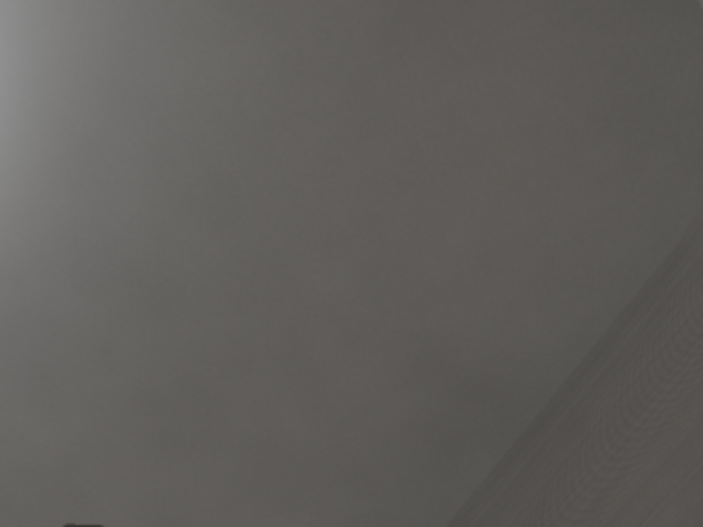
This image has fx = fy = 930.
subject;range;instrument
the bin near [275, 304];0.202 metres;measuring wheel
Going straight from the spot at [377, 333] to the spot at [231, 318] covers 0.032 metres.
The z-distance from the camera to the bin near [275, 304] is 0.202 metres.
